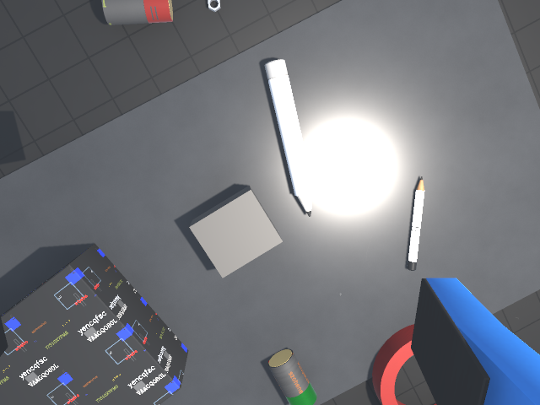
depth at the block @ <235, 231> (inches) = 14.4
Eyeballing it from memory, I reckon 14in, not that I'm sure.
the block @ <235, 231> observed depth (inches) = 14.4
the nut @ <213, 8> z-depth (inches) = 14.3
